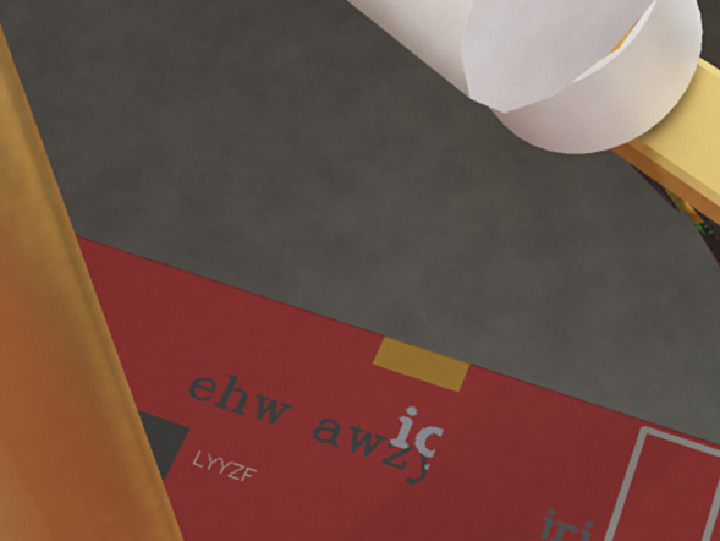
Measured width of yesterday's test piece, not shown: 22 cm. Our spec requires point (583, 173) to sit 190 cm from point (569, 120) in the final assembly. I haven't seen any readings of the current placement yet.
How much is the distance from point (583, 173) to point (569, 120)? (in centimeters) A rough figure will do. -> The distance from point (583, 173) to point (569, 120) is 143 cm.
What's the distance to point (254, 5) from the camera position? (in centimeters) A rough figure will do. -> The range from the camera to point (254, 5) is 202 cm.
